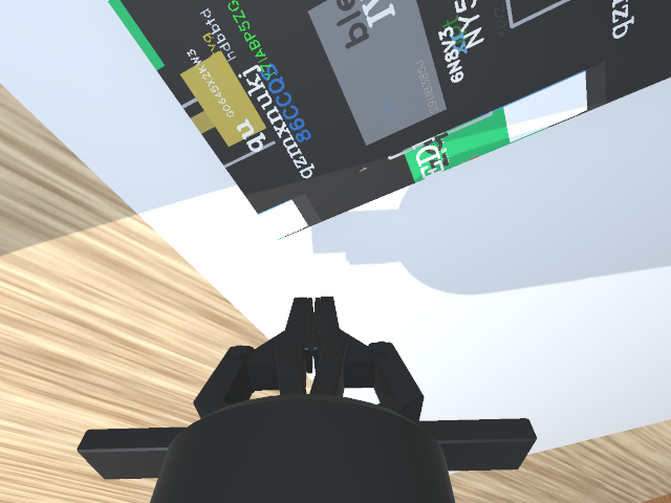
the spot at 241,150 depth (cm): 12.3
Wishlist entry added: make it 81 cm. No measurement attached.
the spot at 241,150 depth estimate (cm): 12.3
